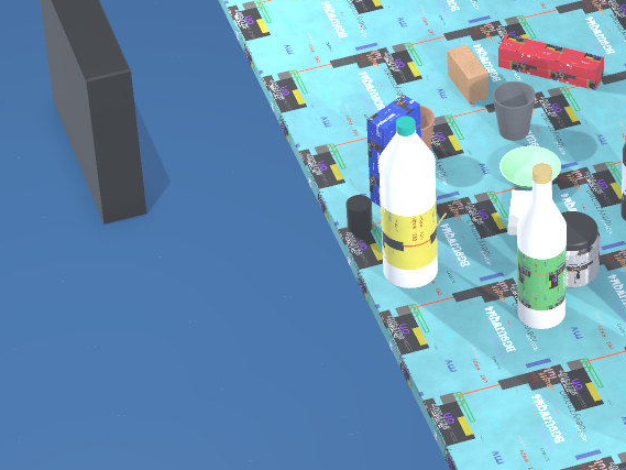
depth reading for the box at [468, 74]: 5.28 m
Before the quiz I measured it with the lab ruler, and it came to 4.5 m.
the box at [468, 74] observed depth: 4.5 m
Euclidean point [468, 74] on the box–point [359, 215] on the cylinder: 0.33 m
